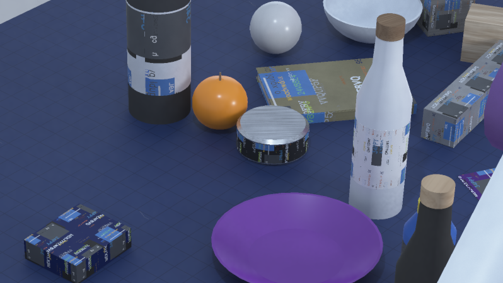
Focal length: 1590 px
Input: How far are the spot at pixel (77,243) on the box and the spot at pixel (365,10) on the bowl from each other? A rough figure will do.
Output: 66 centimetres
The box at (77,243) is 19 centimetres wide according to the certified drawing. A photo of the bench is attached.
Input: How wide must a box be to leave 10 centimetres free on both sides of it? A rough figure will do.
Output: 39 centimetres
